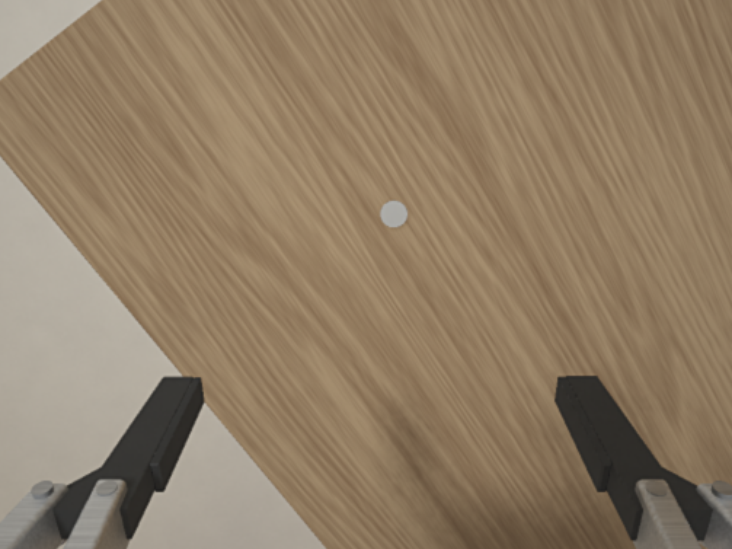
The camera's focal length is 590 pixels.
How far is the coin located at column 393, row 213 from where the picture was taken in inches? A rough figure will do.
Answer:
16
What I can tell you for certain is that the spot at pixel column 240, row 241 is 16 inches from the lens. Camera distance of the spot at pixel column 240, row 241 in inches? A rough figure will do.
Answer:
16
